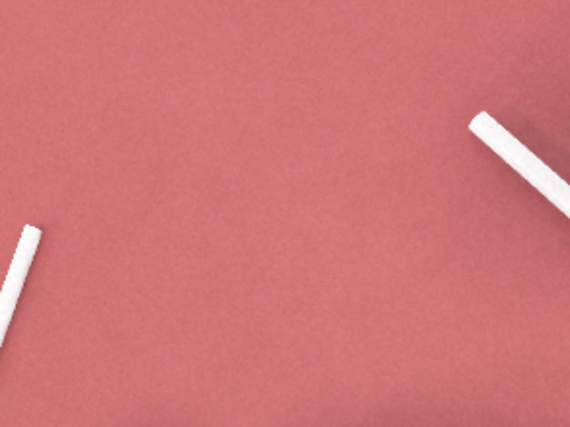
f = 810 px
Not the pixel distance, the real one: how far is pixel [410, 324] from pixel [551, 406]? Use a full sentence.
Measured in 3D, the distance from pixel [410, 324] to pixel [551, 406] is 2.7 cm.
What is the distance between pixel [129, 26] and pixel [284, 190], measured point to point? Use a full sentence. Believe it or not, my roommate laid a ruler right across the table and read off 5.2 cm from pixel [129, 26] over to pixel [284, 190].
Measured point to point, pixel [129, 26] and pixel [284, 190] are 5.2 cm apart.
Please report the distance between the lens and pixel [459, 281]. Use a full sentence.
The distance between the lens and pixel [459, 281] is 14.4 cm.
